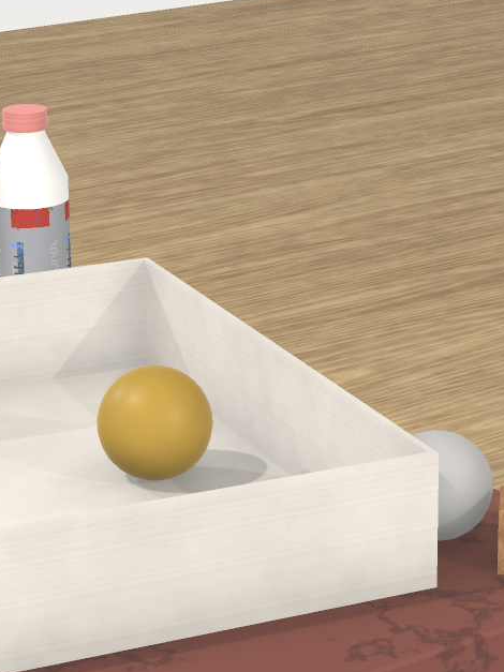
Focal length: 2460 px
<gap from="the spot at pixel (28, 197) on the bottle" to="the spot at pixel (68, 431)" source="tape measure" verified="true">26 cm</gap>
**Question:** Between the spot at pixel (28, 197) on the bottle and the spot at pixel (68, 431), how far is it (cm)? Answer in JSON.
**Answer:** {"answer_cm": 26}

